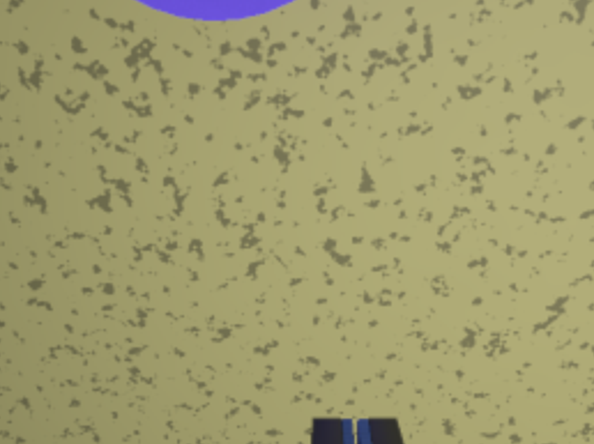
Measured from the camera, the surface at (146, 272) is 297 mm away.
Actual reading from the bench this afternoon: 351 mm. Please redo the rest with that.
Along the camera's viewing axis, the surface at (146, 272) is 351 mm out.
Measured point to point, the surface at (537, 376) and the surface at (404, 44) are 237 mm apart.
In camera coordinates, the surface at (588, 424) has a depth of 403 mm.
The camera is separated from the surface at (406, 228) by 330 mm.
